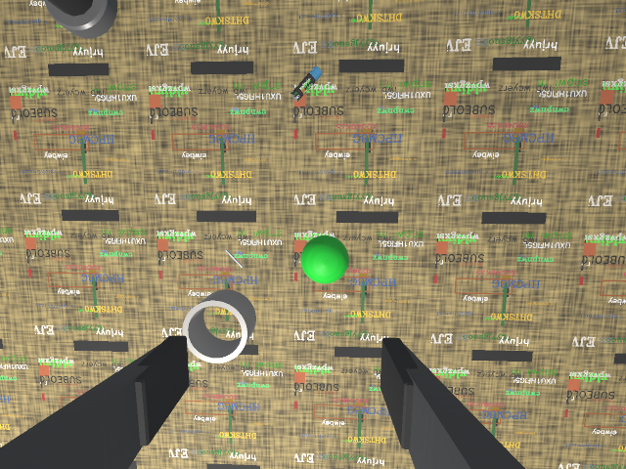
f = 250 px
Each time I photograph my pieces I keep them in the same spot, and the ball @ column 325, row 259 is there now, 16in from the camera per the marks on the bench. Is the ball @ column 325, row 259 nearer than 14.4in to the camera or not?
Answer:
no
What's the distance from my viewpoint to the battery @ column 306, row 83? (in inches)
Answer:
about 17.5in
